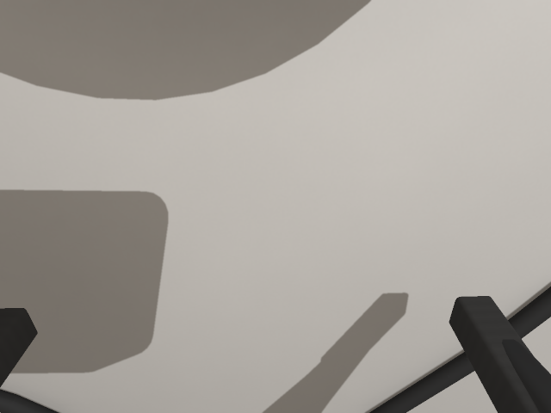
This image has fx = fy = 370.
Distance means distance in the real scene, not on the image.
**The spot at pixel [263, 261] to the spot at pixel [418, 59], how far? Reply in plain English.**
The Euclidean distance from the spot at pixel [263, 261] to the spot at pixel [418, 59] measures 6.7 centimeters.

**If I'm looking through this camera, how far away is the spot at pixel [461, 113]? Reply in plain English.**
Along the camera's viewing axis, the spot at pixel [461, 113] is 9 centimeters out.

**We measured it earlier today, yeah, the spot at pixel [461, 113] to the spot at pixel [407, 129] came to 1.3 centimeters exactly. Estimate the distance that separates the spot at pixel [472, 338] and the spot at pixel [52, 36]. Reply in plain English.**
As the crow flies, the spot at pixel [472, 338] to the spot at pixel [52, 36] is 11.2 centimeters.

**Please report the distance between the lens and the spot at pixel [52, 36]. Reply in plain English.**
The spot at pixel [52, 36] has a depth from the camera of 7.7 centimeters.

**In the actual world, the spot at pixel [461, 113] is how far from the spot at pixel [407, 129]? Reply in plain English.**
Straight-line distance, the spot at pixel [461, 113] to the spot at pixel [407, 129]: 1.3 centimeters.

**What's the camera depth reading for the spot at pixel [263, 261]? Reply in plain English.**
The z-distance from the camera to the spot at pixel [263, 261] is 10.7 centimeters.

